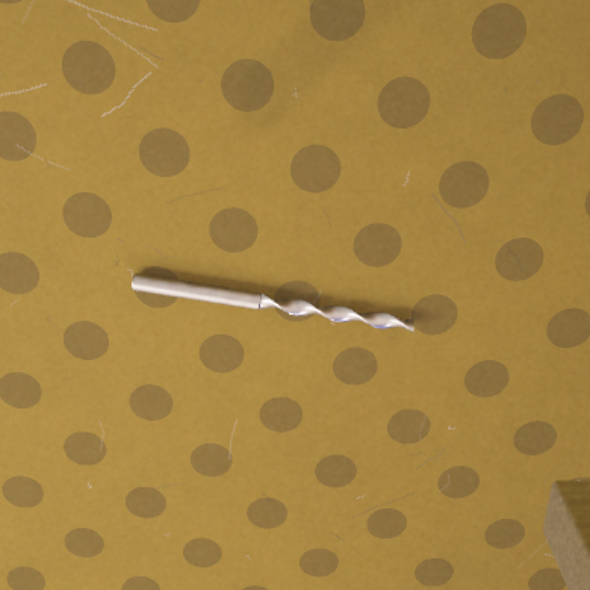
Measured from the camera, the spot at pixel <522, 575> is 23 centimetres away.
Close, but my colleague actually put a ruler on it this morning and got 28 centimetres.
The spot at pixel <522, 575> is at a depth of 28 centimetres.
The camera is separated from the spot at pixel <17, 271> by 22 centimetres.
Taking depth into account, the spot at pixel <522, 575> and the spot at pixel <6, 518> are 18 centimetres apart.
